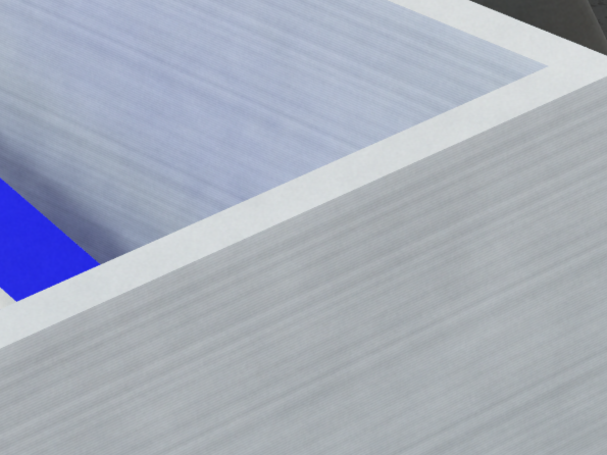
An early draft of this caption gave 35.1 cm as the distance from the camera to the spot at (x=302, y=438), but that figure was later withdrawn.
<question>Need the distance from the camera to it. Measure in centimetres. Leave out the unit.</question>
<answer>118.4</answer>
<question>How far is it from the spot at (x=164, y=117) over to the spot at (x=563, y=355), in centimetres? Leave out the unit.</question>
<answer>15.1</answer>
